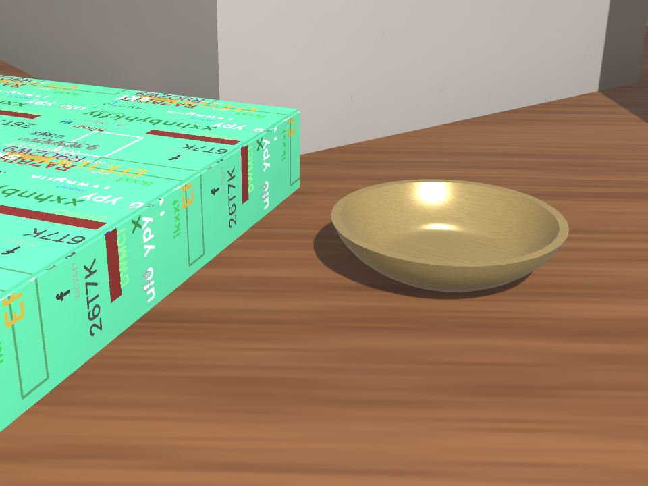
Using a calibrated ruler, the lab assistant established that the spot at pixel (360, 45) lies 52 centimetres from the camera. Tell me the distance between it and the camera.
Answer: 52 centimetres
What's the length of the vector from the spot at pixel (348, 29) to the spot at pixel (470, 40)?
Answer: 9.8 centimetres
